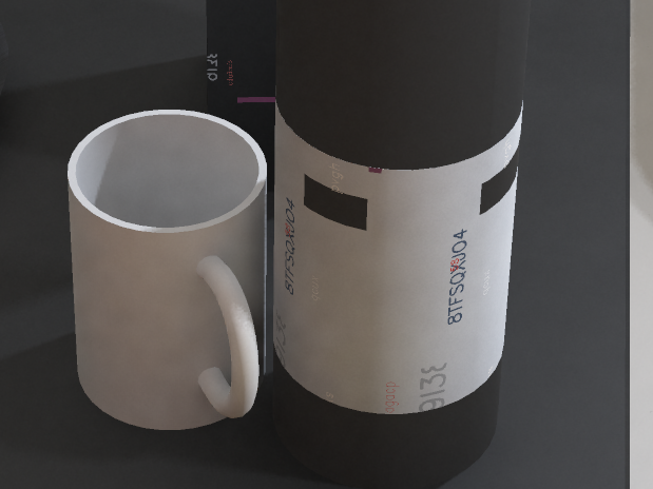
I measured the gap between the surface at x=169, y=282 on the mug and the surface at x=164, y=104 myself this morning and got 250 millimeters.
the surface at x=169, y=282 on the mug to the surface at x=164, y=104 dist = 250 millimeters
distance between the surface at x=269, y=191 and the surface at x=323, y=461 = 195 millimeters
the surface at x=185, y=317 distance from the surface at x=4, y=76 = 251 millimeters
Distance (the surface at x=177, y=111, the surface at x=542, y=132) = 246 millimeters
